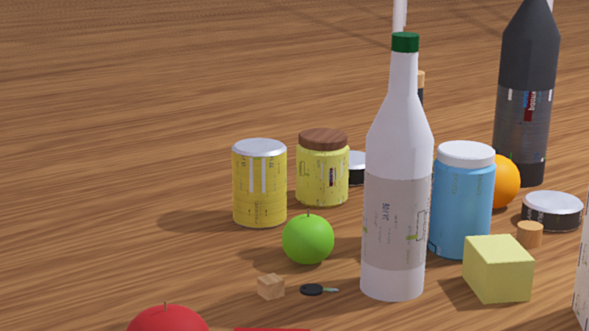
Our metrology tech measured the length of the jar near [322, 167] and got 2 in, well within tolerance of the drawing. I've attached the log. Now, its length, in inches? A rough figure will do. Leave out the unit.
2
